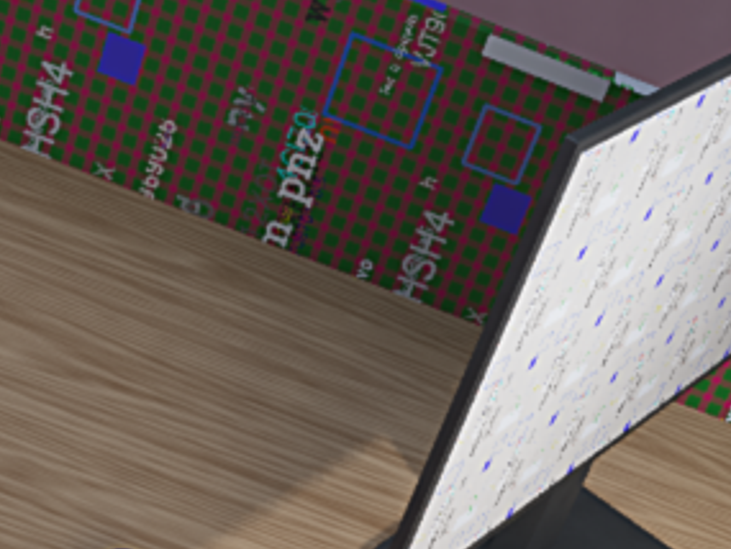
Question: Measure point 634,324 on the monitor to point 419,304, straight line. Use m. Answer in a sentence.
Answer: They're about 0.43 m apart.

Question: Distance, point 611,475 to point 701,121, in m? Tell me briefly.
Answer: About 0.49 m apart.

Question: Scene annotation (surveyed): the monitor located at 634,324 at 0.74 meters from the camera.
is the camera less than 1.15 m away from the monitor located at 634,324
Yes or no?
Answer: Yes.

